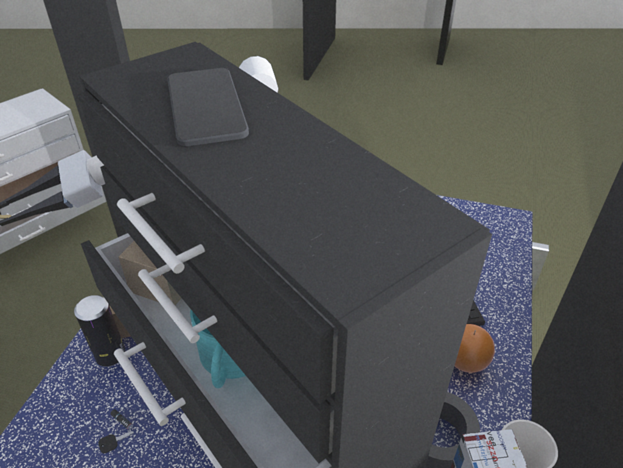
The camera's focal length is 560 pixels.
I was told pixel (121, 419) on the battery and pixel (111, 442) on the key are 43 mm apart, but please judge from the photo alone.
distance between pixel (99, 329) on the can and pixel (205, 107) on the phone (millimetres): 490
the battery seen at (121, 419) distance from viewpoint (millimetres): 896
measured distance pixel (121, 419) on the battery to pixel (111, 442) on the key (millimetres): 36
